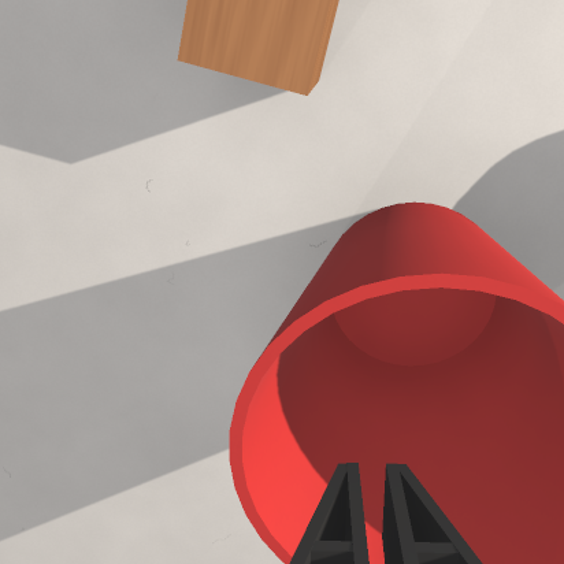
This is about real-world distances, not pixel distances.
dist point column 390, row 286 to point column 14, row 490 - 23.7 cm
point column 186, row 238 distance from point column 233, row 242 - 1.7 cm
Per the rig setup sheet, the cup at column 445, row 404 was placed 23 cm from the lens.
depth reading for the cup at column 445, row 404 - 23 cm
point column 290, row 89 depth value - 18.7 cm
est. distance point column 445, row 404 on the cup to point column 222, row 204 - 10.3 cm
